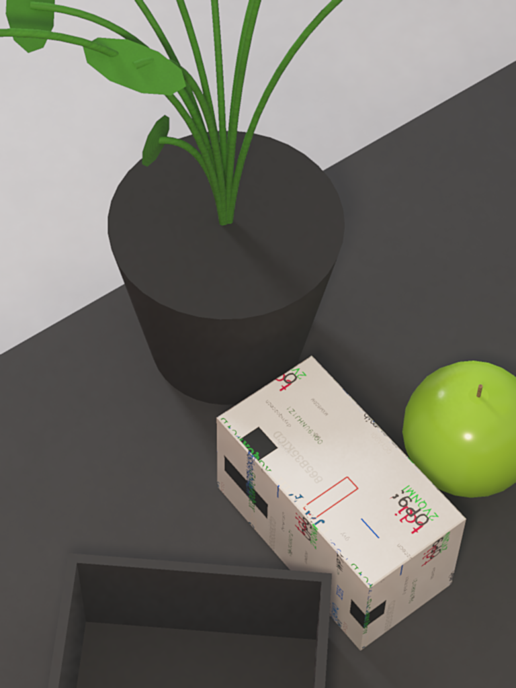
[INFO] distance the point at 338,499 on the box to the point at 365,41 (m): 1.33
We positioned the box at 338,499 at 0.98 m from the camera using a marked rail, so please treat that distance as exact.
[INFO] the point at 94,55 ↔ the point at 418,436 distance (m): 0.3
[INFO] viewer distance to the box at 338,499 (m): 0.98
